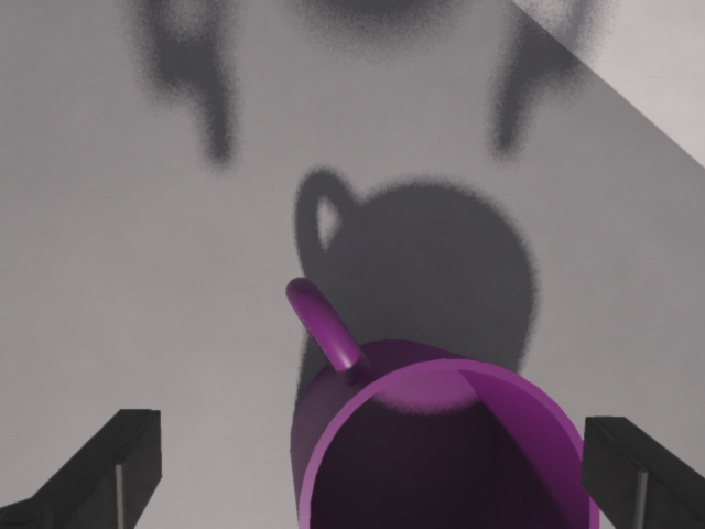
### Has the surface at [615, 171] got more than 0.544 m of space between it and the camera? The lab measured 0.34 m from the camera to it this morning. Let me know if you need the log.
No

